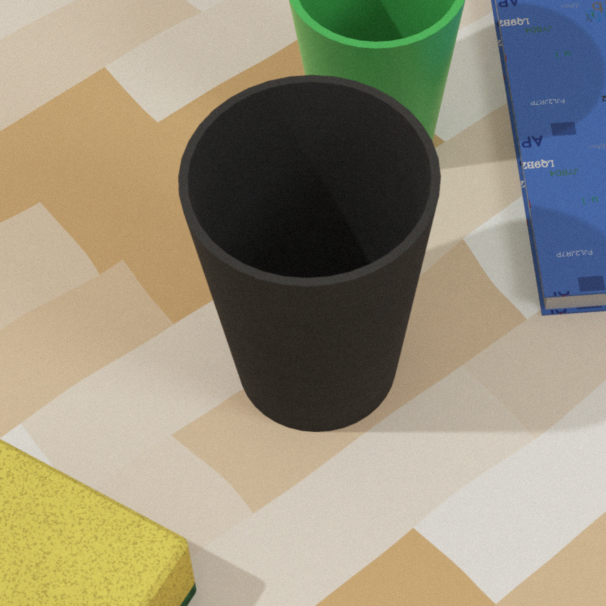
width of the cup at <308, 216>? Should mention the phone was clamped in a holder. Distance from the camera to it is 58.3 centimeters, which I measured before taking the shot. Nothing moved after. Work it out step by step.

Distance from the camera ≈ 58.3 cm (your figure)
Endpoints: (186, 221), (419, 278)
Size in pixels = √((419 - 186)² + (278 - 221)²) = 240 px
Focal length ≈ 1850 px
Actual size = distance from the camera · size in pixels / focal length = 58.3 · 240 / 1850 = 7.6 cm
